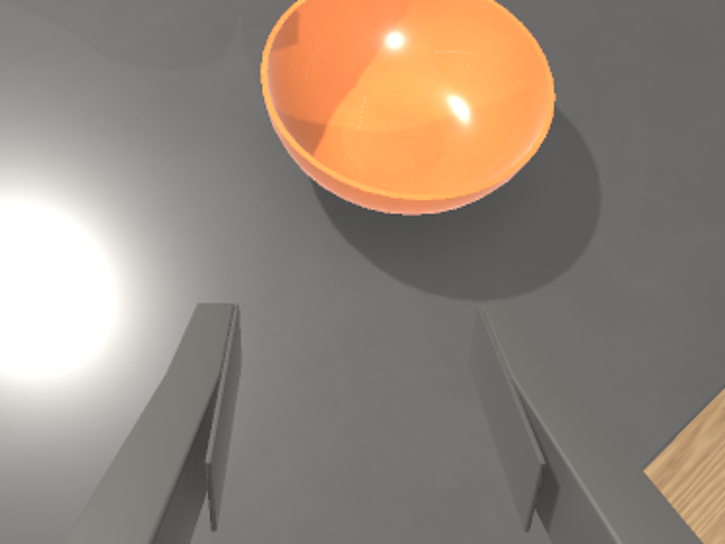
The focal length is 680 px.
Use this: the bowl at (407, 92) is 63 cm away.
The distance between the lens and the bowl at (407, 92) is 63 cm.
